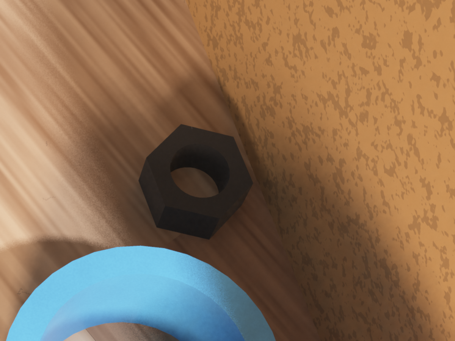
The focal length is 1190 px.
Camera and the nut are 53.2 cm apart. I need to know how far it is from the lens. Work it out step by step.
Depth = 53.2 cm (your figure)
Answer: 53.2 cm
